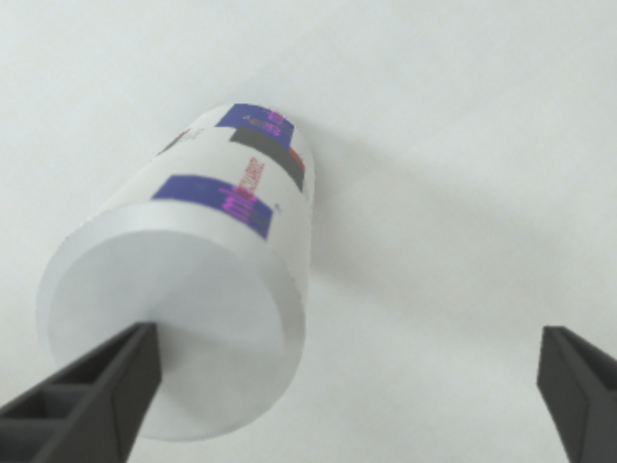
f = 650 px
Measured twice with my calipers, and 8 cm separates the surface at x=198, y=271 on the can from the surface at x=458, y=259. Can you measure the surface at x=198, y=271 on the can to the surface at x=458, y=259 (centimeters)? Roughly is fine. 8
